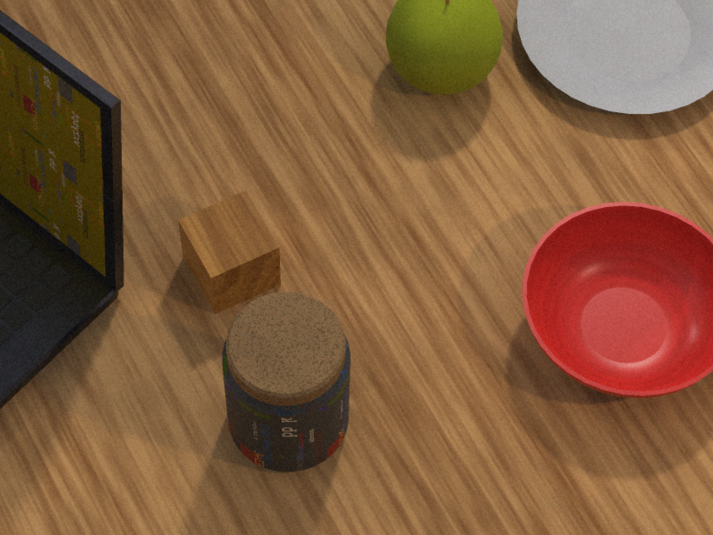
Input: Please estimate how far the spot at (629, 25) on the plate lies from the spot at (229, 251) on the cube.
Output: Roughly 36.6 cm.
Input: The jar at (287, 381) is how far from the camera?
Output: The depth is 114.9 cm.
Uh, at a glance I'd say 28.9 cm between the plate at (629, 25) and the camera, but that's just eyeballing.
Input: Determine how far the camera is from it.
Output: It's roughly 141.8 cm from the lens.
